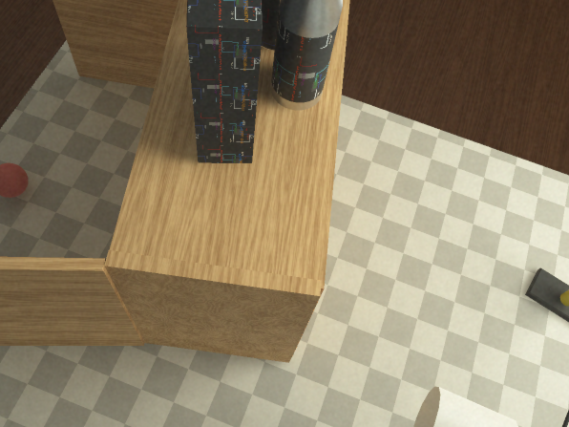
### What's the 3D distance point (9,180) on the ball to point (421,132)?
73.3 cm

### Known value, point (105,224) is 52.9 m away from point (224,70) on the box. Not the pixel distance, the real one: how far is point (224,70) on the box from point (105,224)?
I think there's been a mix-up: it looks like 52.9 cm, not 52.9 m.

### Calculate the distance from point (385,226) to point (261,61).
40.7 cm

